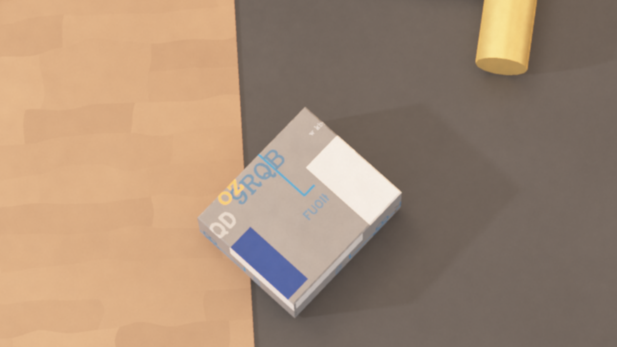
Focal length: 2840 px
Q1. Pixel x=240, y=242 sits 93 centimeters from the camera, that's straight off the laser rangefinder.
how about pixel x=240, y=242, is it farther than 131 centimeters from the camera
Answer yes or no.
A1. no

